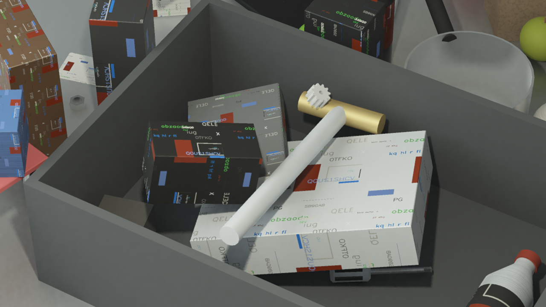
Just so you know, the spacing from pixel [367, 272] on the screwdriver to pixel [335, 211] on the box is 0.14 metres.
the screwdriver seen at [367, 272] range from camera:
2.66 metres
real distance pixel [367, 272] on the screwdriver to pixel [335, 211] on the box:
0.14 metres
